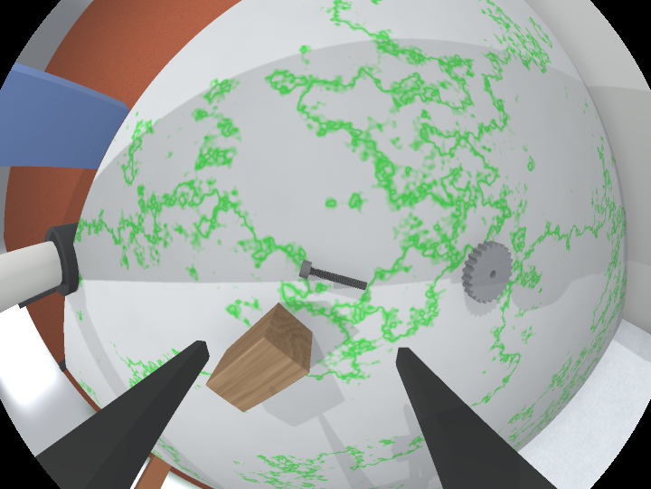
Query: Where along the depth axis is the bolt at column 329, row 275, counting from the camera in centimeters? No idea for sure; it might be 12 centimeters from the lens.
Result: Roughly 14.3 centimetres.
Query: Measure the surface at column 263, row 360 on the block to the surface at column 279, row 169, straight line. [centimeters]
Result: Roughly 11.7 centimetres.
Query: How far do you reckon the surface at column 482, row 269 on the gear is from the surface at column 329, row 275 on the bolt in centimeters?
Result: Roughly 11.6 centimetres.
